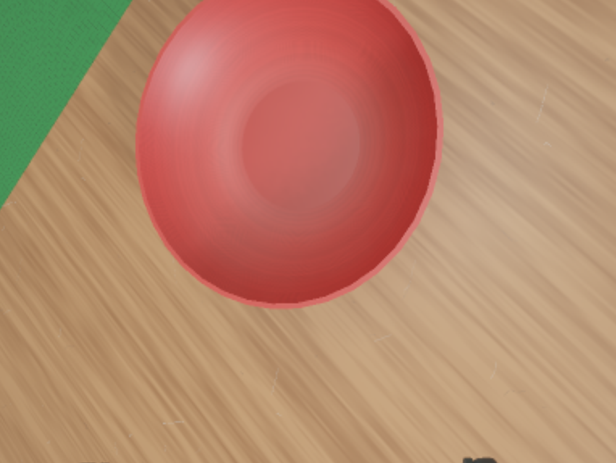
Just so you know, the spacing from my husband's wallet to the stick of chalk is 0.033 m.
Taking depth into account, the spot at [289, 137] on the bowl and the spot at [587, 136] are 0.165 m apart.
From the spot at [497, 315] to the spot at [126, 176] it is 0.269 m.
